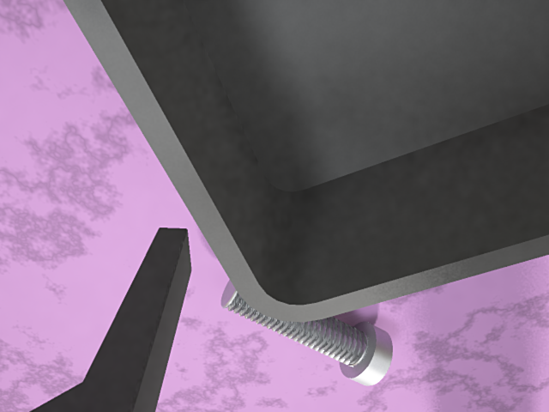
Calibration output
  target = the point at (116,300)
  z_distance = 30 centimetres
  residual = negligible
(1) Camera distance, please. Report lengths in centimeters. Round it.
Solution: Using the given value, 30 centimetres.
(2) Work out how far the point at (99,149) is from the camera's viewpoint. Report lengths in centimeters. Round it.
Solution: 24 centimetres from the camera.
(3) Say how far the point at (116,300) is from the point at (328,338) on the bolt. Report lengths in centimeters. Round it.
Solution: Straight line: 15 centimetres.
